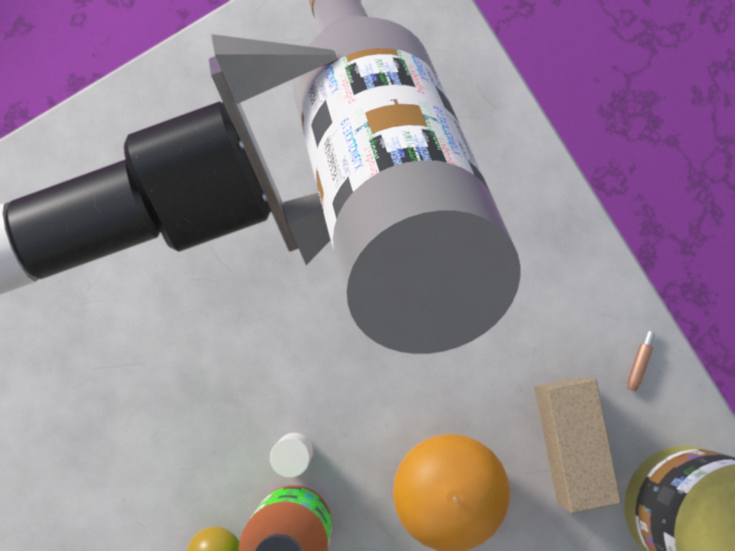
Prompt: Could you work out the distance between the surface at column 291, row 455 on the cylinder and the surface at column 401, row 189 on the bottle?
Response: Approximately 37.9 cm.

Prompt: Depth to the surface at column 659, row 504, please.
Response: 85.1 cm from the camera.

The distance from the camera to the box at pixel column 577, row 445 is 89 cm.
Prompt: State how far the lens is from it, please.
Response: The depth is 89 cm.

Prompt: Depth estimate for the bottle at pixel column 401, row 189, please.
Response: It's 55.8 cm away.

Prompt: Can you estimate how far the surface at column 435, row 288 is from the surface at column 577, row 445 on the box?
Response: Straight line: 36 cm.

